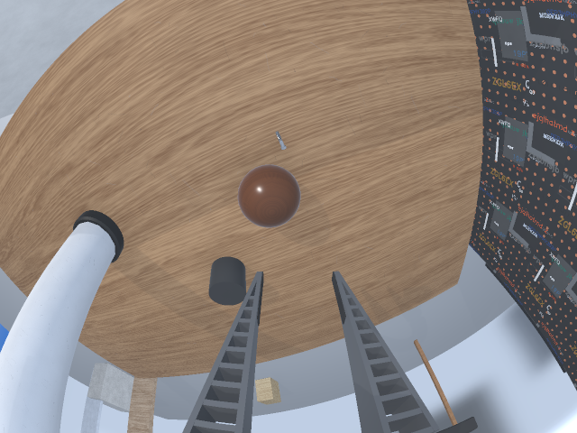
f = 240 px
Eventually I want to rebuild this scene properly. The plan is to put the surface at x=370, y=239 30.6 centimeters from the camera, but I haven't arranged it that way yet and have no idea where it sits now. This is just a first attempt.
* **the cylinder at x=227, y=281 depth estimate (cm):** 30.5
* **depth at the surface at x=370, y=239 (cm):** 37.5
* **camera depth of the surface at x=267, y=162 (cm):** 27.9
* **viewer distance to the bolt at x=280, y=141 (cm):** 26.2
